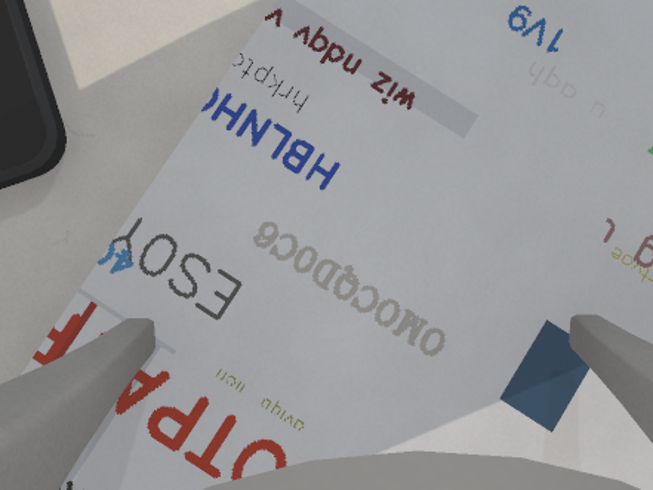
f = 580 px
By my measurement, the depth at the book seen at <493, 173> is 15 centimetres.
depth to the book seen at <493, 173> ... 15 centimetres
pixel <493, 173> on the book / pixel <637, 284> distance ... 4.7 centimetres
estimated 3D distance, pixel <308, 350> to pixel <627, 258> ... 8.5 centimetres
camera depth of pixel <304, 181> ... 15.1 centimetres
